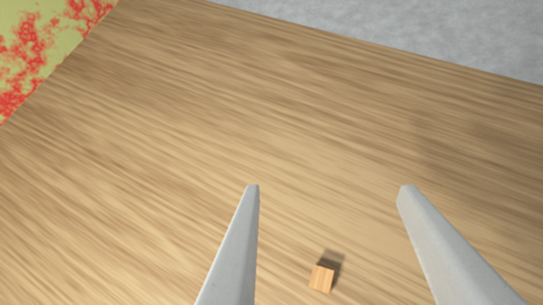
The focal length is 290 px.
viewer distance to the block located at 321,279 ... 32.5 centimetres
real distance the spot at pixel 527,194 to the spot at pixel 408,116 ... 16.4 centimetres
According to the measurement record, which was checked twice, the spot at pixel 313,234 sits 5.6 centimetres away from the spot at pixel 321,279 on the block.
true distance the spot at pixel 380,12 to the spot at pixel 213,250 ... 161 centimetres
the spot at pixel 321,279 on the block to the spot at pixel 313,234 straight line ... 5.6 centimetres
